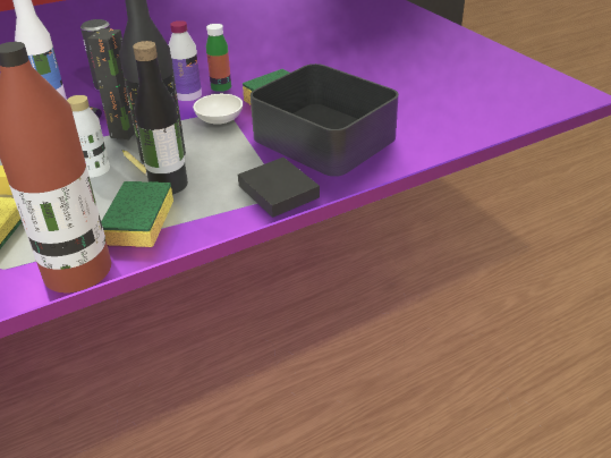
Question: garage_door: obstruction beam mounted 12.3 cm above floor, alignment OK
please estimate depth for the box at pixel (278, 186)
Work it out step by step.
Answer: Physical size: about 8.9 cm
Edge pixels: (251, 197), (304, 174)
Size in the image = sqrt((304 - 251)^2 + (197 - 174)^2) = 58 px
Focal length: about 640 px
Depth = focal length * physical size / size in the image = 640 * 8.9 / 58 = 98.2 cm
